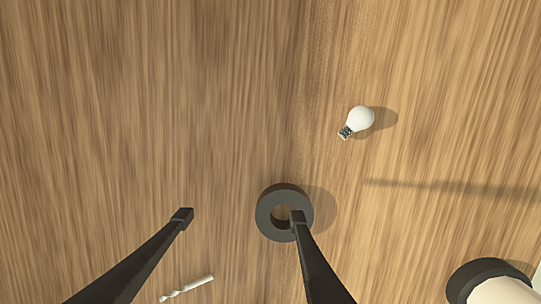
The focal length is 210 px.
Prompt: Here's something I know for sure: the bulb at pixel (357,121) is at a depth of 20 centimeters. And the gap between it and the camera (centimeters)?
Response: 20 centimeters

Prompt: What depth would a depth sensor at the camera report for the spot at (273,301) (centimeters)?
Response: 27.8 centimeters

